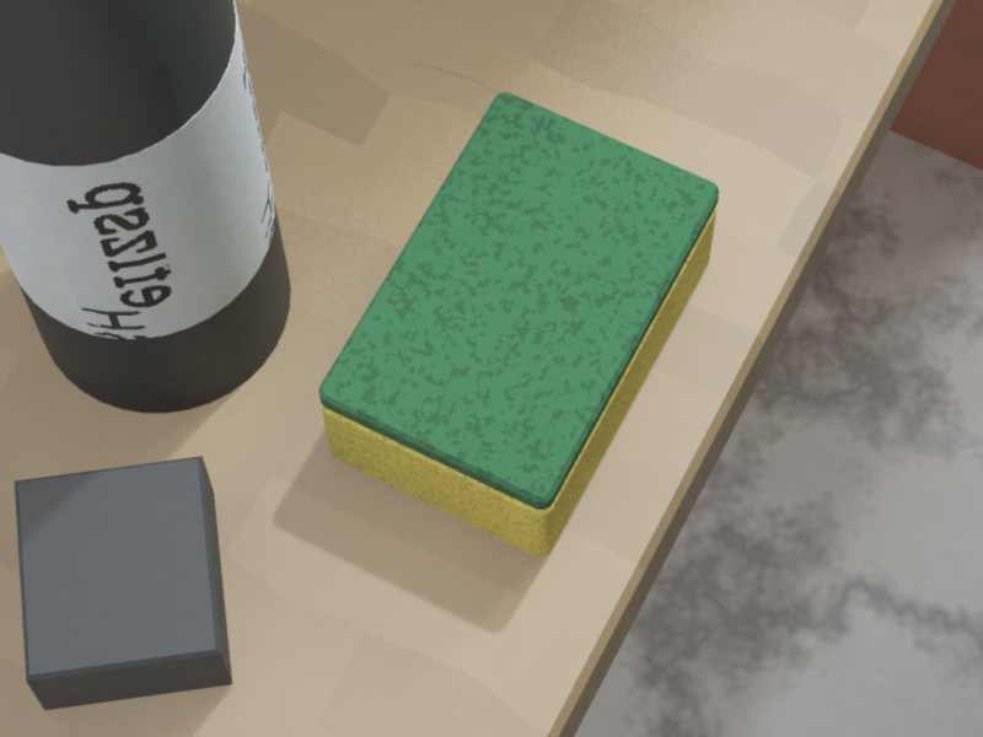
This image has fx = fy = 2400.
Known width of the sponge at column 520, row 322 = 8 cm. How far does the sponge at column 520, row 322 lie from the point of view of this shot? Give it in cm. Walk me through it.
True size ≈ 8.0 cm (as stated)
Edge pixels: (400, 253), (642, 385)
Size in pixels = √((642 − 400)² + (385 − 253)²) = 276 px
Depth = focal length × true size / size in pixels = 2400 × 8.0 / 276 = 69.6 cm
